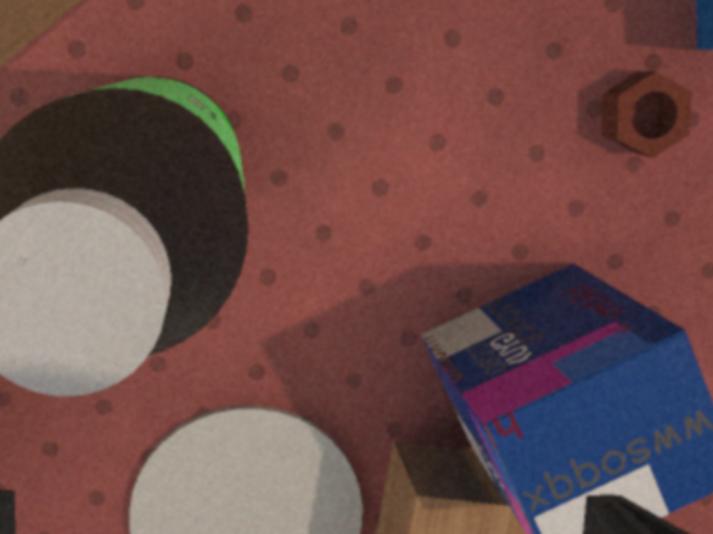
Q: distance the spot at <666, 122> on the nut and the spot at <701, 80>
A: 23 mm
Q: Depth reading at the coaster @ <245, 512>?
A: The depth is 333 mm.
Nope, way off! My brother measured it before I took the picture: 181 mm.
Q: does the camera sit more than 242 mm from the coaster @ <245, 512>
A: no
